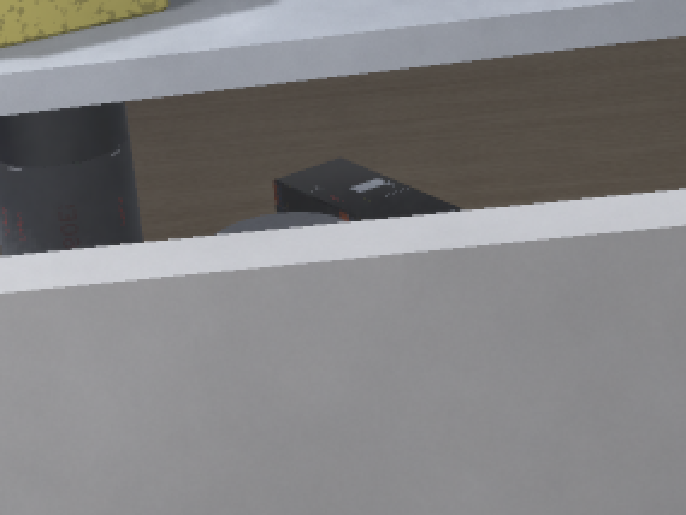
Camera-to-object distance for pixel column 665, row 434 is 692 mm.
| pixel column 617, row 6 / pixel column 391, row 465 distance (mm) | 513 |
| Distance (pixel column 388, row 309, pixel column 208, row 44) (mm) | 510 |
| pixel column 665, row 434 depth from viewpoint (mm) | 692 |
